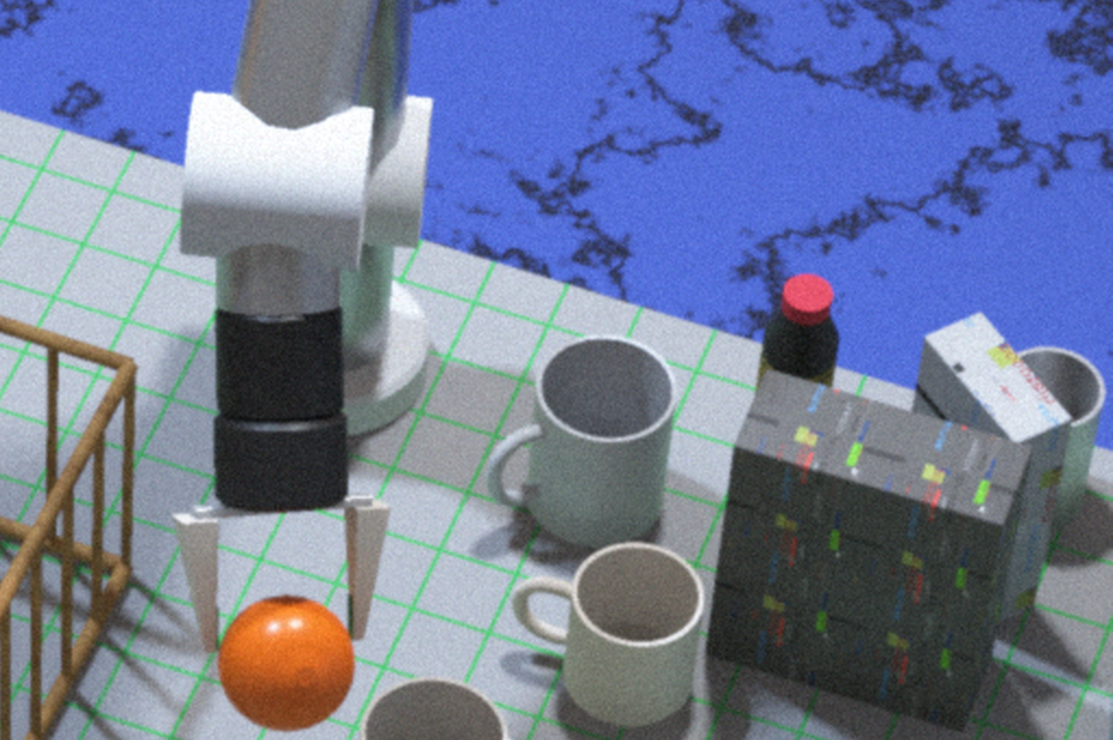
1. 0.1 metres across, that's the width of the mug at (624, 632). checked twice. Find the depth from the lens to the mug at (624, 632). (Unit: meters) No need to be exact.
The range from the camera to the mug at (624, 632) is 4.1 metres.
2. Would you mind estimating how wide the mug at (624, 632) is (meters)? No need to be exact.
The true width of the mug at (624, 632) is 0.1 metres.
